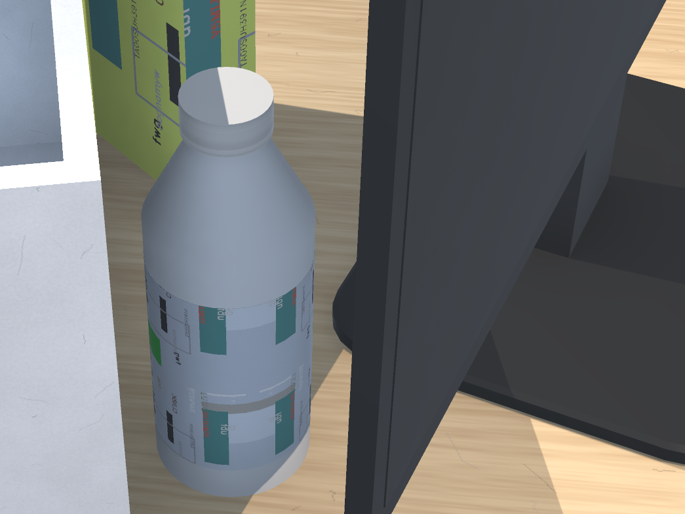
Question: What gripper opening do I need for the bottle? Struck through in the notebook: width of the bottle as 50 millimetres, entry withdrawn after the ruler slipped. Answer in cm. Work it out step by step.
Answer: Distance: about 56.1 cm
Opposite edges: (145, 281), (313, 281)
Size in pixels = 313 - 145 = 168 px
Focal length: about 1670 px
Real size = distance * size in pixels / focal length = 56.1 * 168 / 1670 = 5.6 cm
